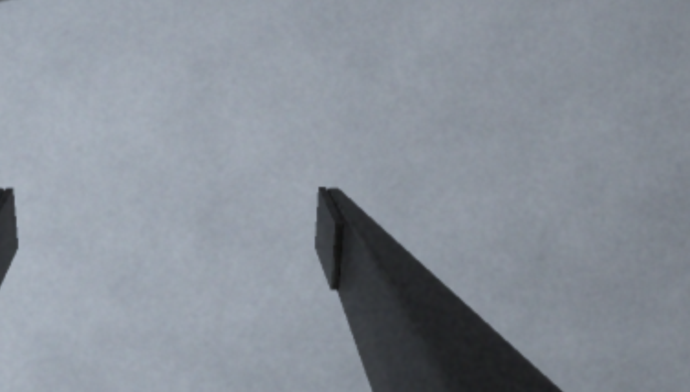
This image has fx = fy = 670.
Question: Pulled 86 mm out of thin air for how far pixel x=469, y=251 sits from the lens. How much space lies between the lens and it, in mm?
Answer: 365 mm

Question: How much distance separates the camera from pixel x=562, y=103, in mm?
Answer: 334 mm

